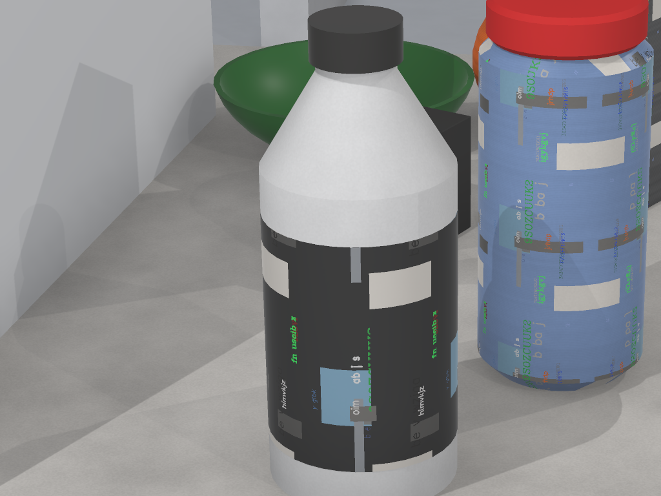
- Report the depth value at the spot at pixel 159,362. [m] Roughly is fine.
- The camera is 0.81 m from the spot at pixel 159,362.
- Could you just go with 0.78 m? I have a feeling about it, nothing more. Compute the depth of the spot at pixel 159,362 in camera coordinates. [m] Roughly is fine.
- I'd estimate 0.81 m.
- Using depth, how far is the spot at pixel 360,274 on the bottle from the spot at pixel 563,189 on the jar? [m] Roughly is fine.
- 0.11 m
